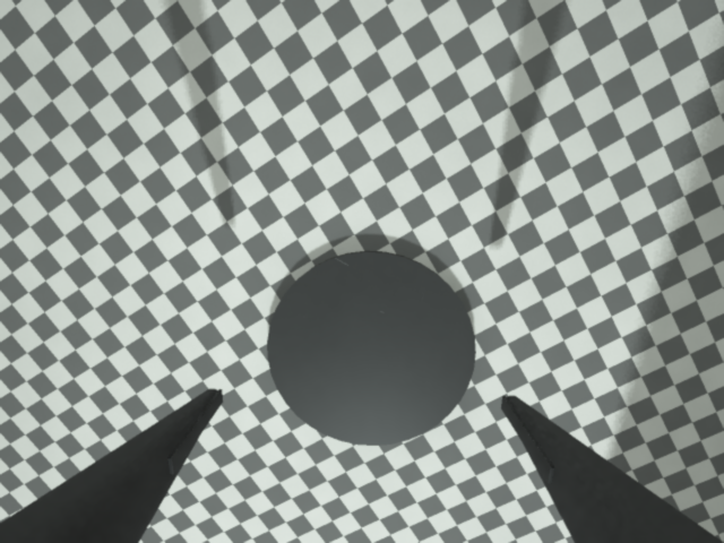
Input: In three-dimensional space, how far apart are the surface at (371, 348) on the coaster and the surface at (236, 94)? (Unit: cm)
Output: 12
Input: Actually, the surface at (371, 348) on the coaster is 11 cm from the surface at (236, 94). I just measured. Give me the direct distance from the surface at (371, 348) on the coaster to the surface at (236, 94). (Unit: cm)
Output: 11
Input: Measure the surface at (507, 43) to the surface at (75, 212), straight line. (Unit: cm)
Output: 17.6
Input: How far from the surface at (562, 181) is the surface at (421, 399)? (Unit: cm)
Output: 10.2
